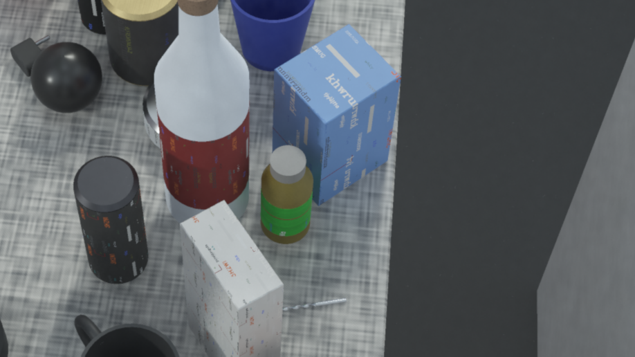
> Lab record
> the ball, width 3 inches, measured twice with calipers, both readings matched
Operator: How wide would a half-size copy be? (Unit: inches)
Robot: 1.5 inches
